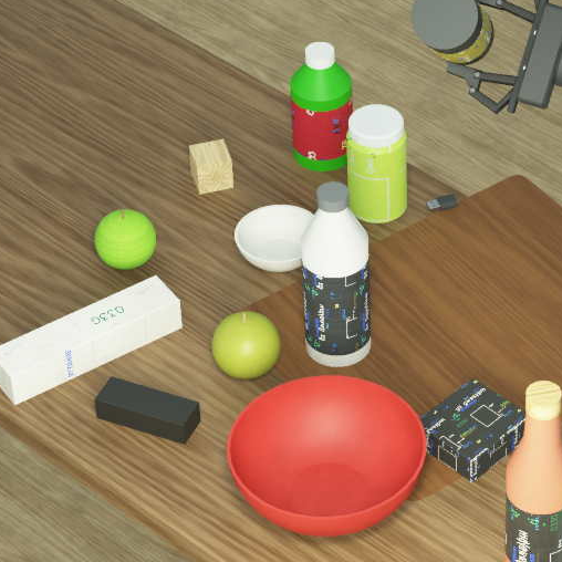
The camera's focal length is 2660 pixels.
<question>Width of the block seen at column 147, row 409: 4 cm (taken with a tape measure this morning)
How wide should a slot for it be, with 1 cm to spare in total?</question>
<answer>5 cm.</answer>
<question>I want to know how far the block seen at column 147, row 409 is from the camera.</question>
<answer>253 cm.</answer>
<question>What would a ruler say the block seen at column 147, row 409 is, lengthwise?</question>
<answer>10 cm.</answer>
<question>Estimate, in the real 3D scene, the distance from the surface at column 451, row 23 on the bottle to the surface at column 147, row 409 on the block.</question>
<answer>48 cm.</answer>
